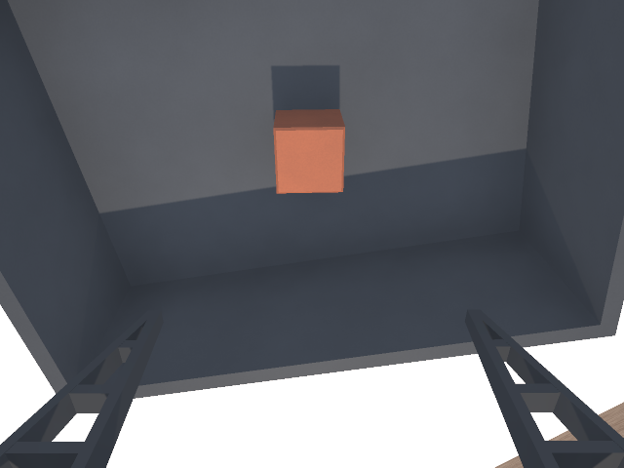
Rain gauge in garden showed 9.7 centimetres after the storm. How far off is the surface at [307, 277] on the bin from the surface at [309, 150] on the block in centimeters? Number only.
8.4

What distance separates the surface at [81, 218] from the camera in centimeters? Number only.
24.3

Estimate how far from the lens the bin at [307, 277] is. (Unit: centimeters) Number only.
26.8

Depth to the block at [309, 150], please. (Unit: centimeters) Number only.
21.4

